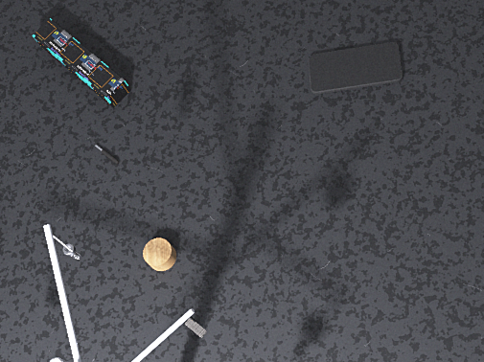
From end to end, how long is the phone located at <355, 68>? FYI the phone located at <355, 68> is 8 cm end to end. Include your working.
True span = 8.0 cm (your figure)
Answer: 8.0 cm
